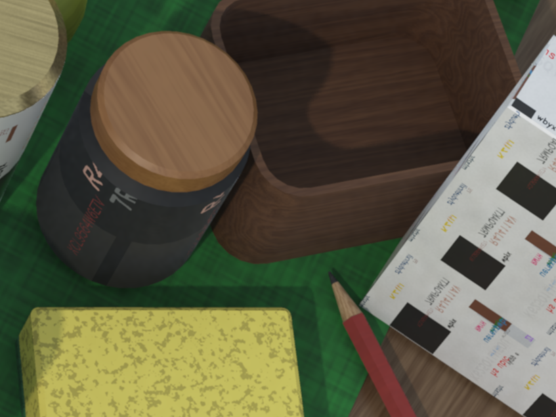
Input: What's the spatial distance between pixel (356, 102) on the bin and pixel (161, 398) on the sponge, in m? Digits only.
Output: 0.174
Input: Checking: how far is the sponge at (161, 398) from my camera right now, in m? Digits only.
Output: 1.206
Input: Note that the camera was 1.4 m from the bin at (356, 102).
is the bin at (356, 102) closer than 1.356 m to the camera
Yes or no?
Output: no
